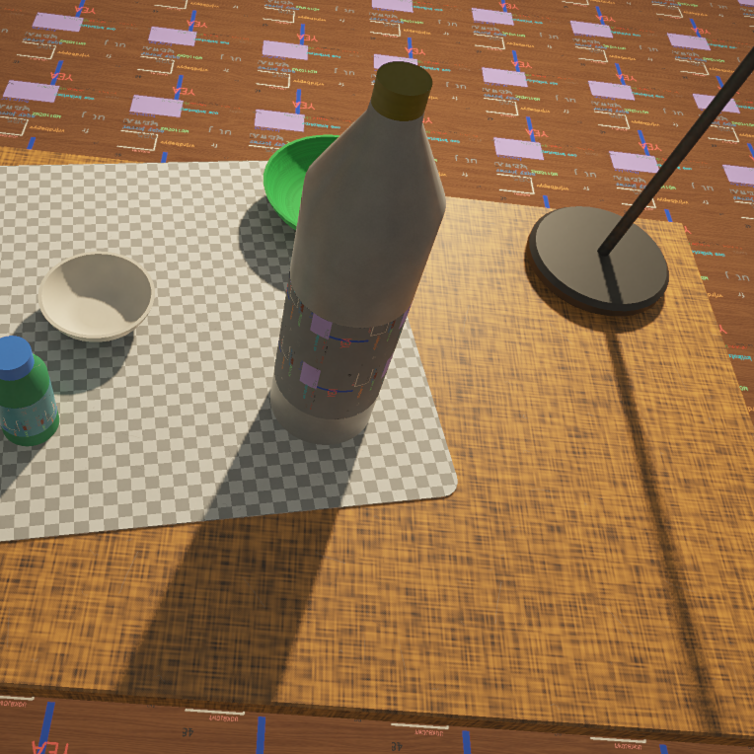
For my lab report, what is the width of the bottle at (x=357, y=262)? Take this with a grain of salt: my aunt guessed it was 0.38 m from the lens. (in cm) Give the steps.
Depth ≈ 48.4 cm
Edge pixels: (296, 229), (422, 275)
Size in the image = √((422 - 296)² + (275 - 229)²) = 134 px
Focal length ≈ 780 px
Physical size = depth · size in the image / focal length = 48.4 · 134 / 780 = 8.3 cm
